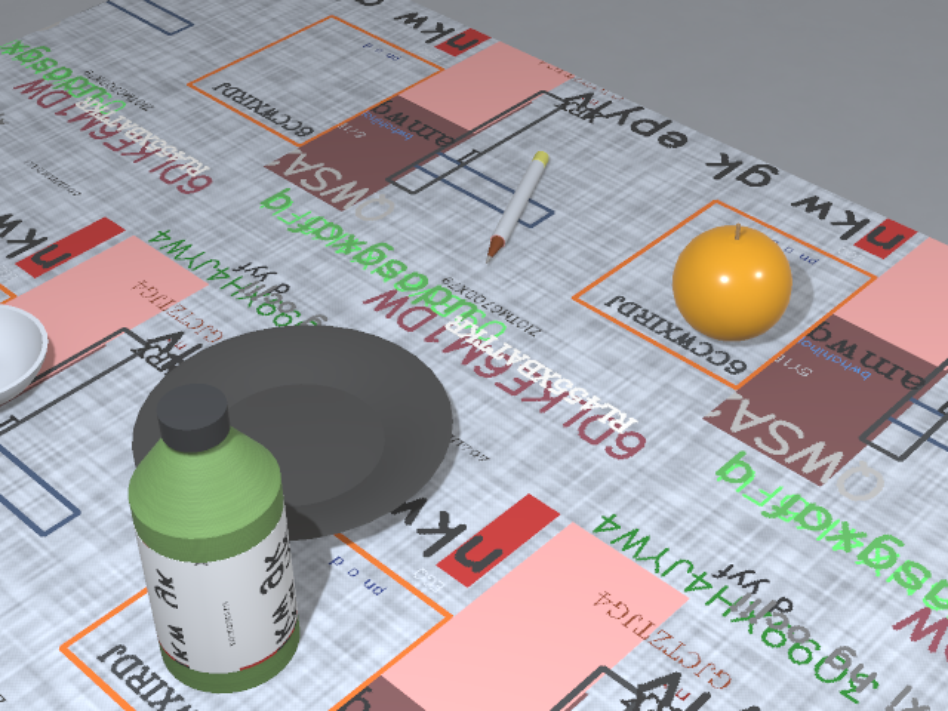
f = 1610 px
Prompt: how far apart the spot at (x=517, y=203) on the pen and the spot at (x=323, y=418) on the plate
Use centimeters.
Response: about 23 cm

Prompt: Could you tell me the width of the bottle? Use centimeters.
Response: about 6.5 cm

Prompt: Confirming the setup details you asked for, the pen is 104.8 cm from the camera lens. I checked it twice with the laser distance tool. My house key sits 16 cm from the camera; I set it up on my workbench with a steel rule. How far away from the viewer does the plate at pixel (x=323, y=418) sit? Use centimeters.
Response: about 89.9 cm

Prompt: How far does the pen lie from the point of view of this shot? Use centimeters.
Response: 104.8 cm

